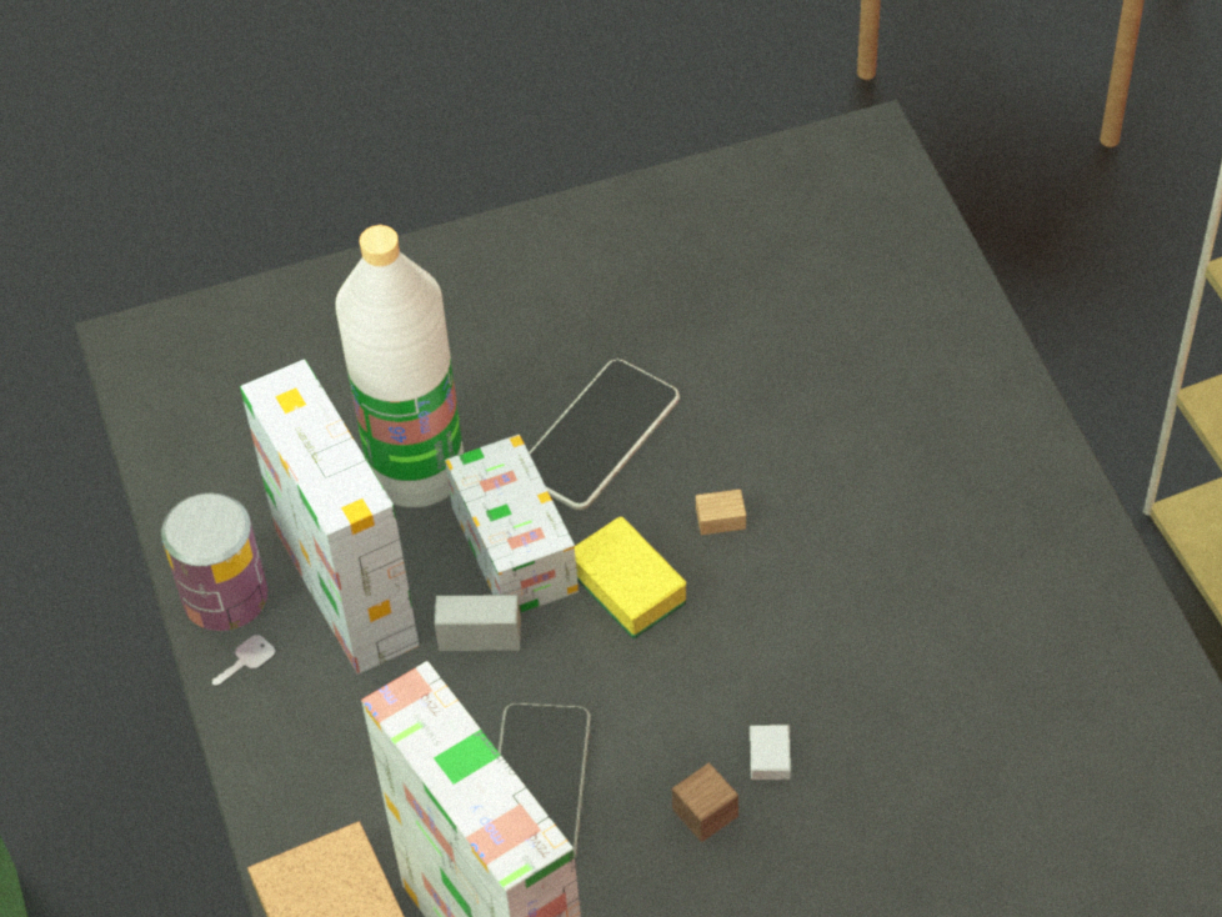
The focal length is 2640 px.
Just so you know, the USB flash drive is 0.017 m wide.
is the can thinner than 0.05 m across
no
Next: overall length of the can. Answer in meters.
0.12 m
